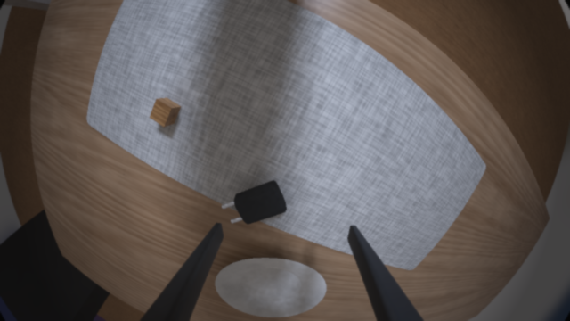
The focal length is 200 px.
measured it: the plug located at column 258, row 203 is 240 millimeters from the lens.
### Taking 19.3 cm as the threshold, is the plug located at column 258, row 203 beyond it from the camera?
Yes

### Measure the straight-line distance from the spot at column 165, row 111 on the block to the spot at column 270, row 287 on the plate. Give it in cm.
Roughly 35.2 cm

